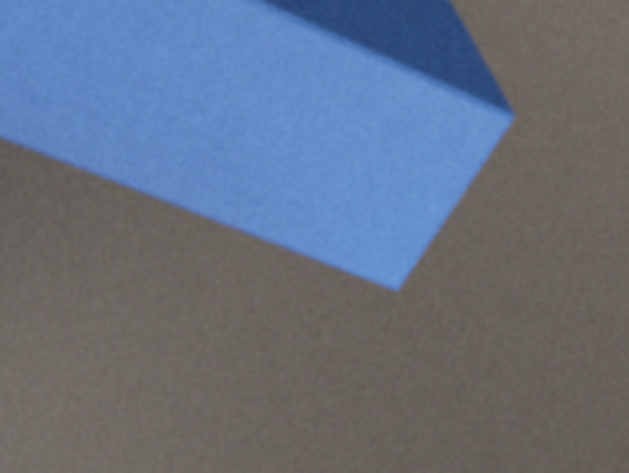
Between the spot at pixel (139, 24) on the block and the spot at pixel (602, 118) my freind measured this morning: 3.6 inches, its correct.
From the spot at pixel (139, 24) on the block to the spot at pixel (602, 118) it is 3.6 inches.
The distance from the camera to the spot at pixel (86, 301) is 8.4 inches.
